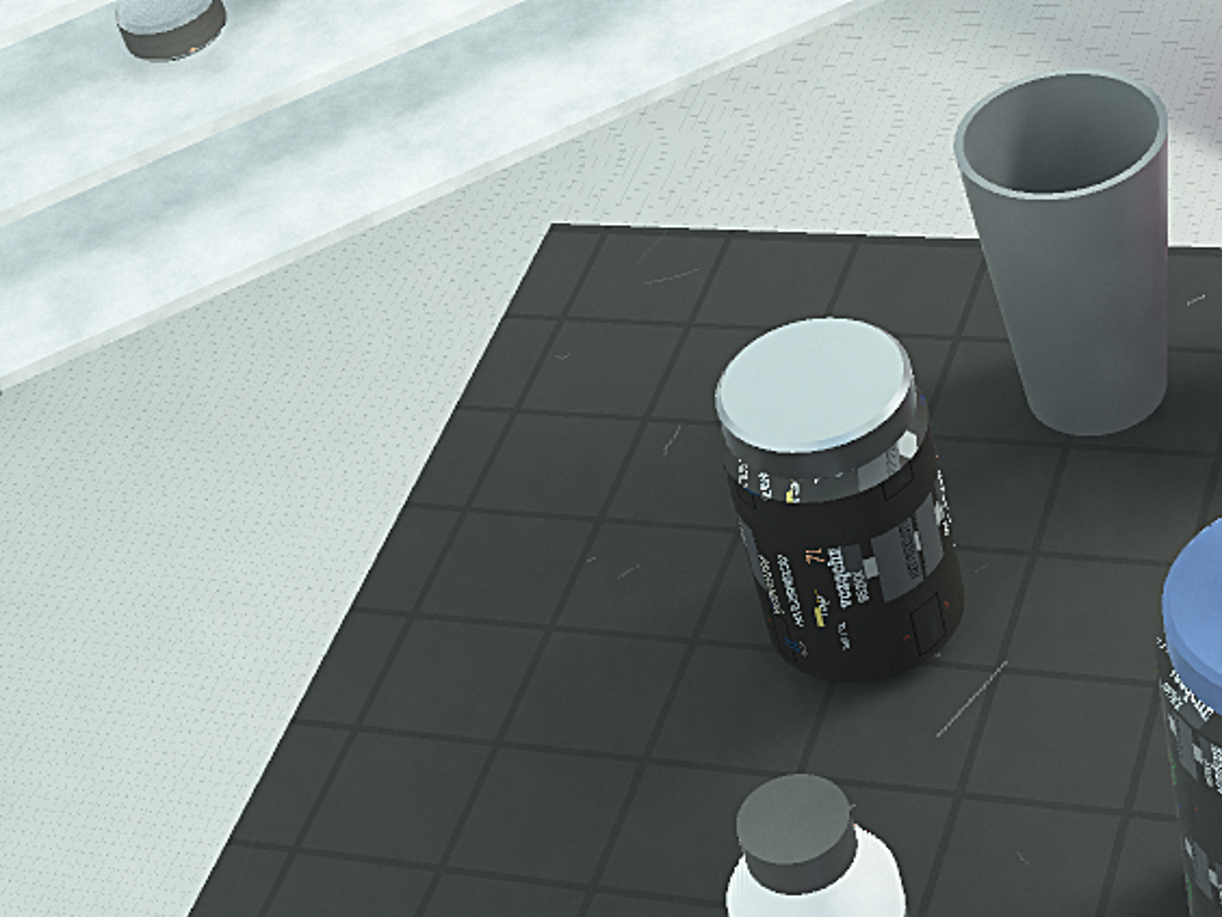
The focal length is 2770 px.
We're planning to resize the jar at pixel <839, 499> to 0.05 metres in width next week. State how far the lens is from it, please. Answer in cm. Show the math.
Real span ~ 6.3 cm
Endpoints: (740, 525), (942, 474)
Span in the image = sqrt((942 - 740)**2 + (525 - 474)**2) = 208 px
Distance = focal length * real span / span in the image = 2770 * 6.3 / 208 = 83.9 cm
